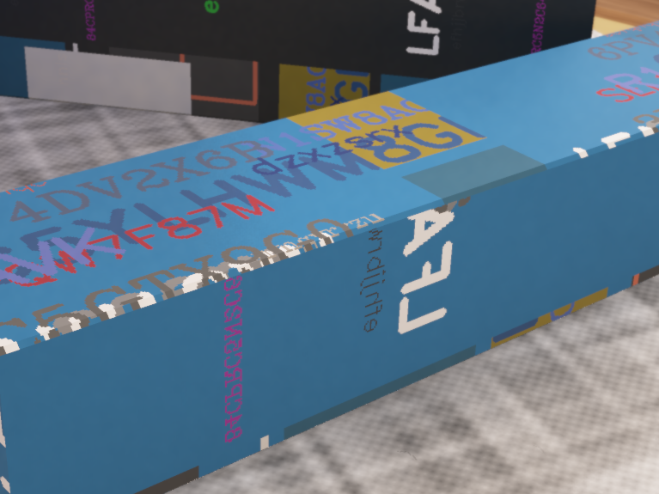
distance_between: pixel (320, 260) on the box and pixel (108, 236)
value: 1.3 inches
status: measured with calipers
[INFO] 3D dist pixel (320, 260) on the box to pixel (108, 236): 1.3 inches.
